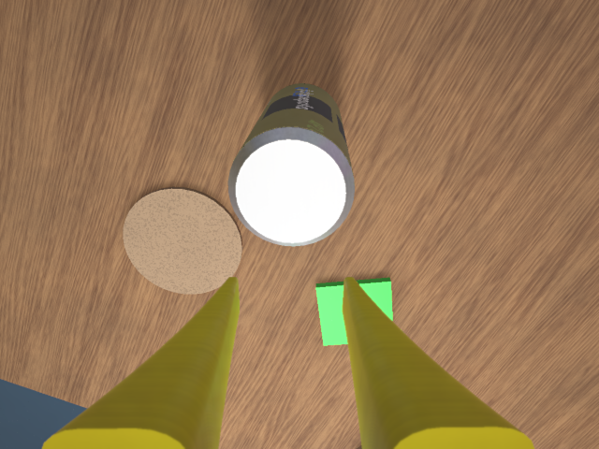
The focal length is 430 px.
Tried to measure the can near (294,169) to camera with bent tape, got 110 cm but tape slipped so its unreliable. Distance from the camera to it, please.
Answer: 17.3 cm.
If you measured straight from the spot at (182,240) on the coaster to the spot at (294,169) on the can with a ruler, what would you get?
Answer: 19.1 cm.
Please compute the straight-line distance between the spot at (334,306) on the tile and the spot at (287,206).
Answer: 19.4 cm.
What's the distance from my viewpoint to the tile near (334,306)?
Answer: 35.6 cm.
